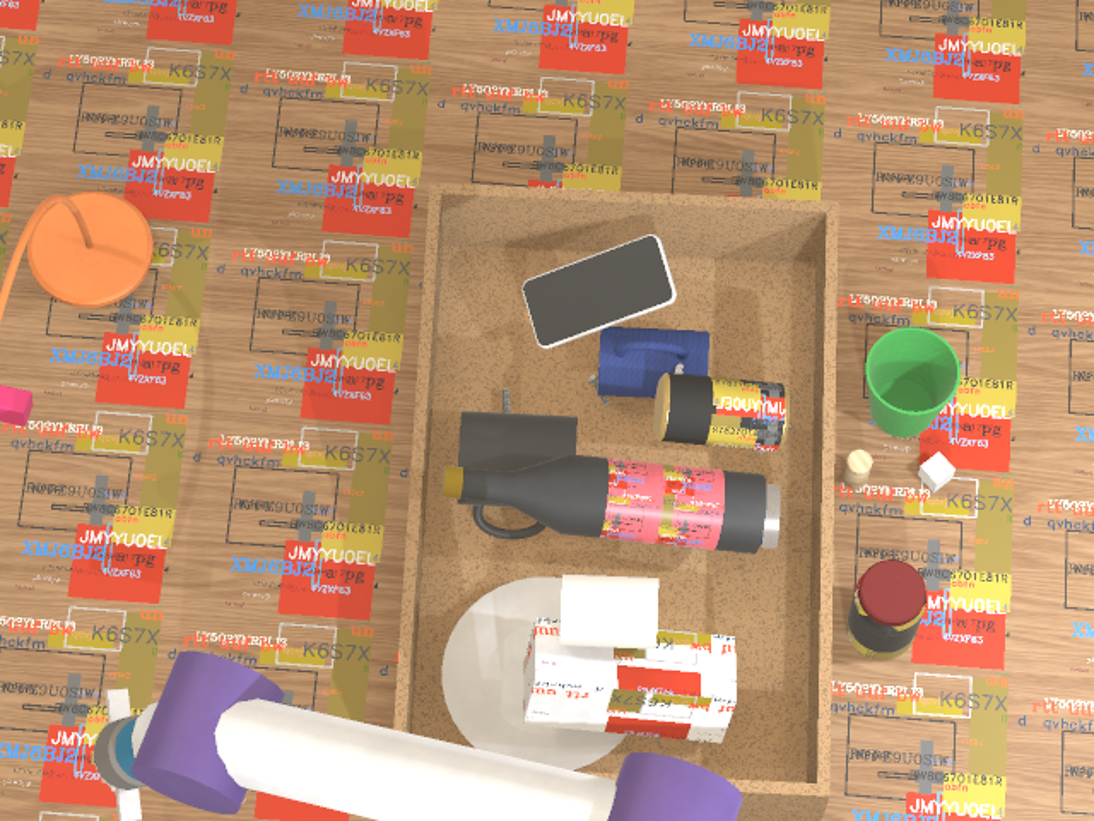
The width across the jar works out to 7 centimetres.
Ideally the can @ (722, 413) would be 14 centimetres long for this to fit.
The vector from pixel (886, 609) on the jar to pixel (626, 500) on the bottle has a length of 26 centimetres.
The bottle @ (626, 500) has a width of 7 centimetres.
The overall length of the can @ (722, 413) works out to 13 centimetres.
